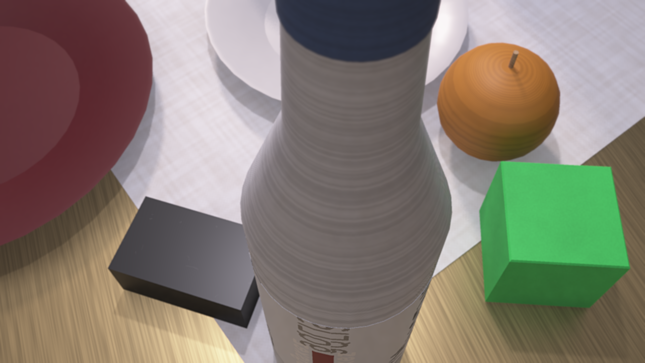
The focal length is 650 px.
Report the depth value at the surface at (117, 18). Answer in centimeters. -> 38.7cm or so.
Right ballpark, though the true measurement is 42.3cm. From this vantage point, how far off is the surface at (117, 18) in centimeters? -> Depth: 42.3cm.
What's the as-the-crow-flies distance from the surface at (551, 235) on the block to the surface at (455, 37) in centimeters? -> It comes to 16.2cm.
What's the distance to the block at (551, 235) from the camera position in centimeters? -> It's 30.2cm away.
